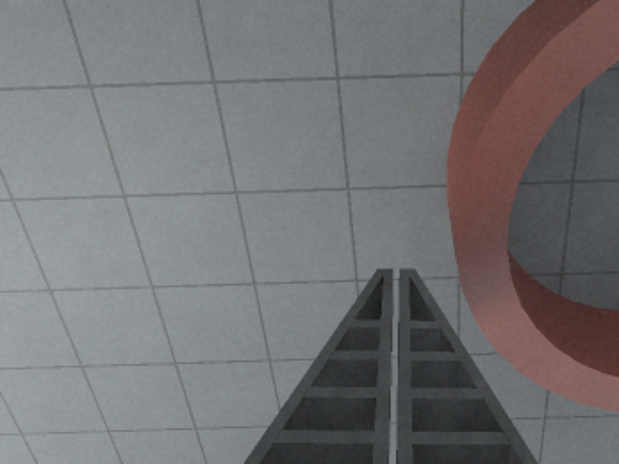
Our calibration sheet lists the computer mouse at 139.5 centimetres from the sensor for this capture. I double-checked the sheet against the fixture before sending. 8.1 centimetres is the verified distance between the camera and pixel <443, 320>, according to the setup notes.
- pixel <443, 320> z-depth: 8.1 centimetres
